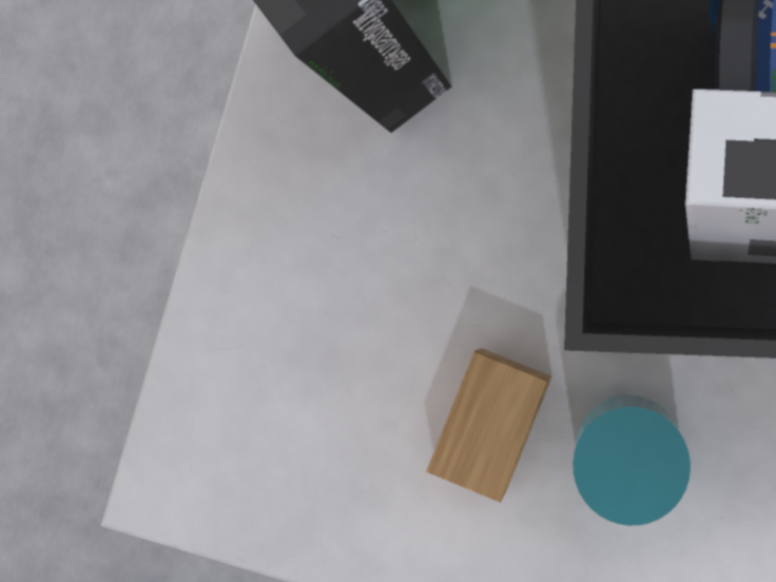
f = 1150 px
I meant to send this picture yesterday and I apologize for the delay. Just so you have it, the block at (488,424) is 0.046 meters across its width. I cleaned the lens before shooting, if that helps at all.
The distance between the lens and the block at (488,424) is 0.658 meters.
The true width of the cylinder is 0.062 meters.
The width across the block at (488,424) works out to 0.046 meters.
